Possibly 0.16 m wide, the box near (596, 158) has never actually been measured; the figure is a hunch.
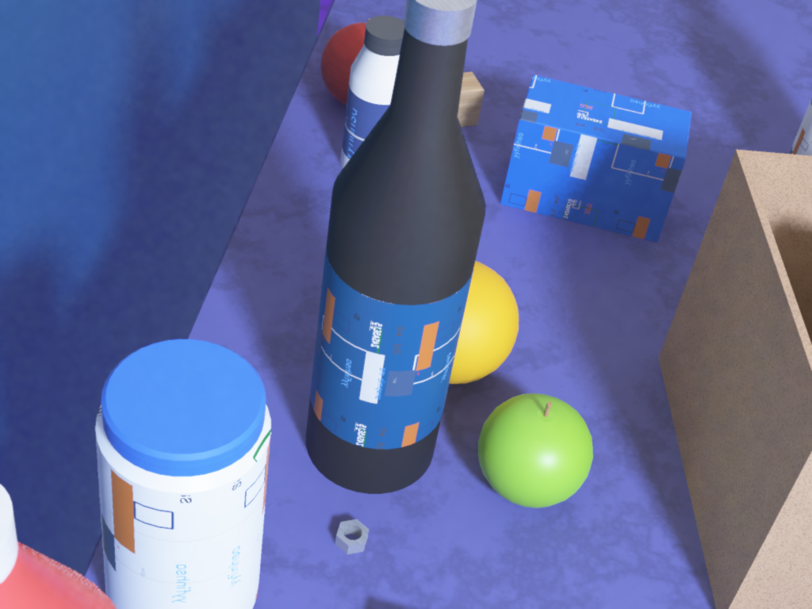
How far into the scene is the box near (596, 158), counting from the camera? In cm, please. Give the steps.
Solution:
Actual size ~ 11.5 cm
Opposite edges: (515, 138), (679, 178)
Size in the image = sqrt((679 - 515)**2 + (178 - 138)**2) = 169 px
Focal length ~ 1300 px
Distance = focal length * actual size / size in the image = 1300 * 11.5 / 169 = 88.5 cm
